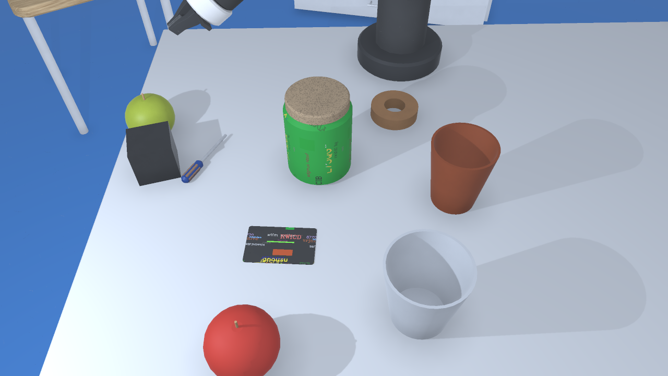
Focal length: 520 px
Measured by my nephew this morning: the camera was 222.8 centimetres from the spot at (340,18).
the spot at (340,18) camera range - 222.8 centimetres
